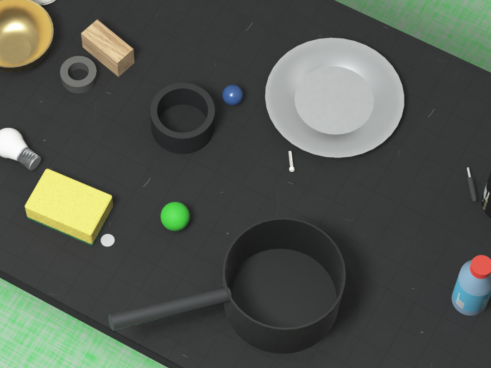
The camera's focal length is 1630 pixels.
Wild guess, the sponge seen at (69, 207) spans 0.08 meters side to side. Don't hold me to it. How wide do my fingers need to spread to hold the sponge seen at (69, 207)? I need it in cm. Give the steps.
Distance ≈ 236.8 cm
Edges: (58, 231), (79, 182)
Apparent size = sqrt((79 - 58)^2 + (231 - 182)^2) = 53 px
True size = distance * apparent size / focal length = 236.8 * 53 / 1630 = 7.7 cm
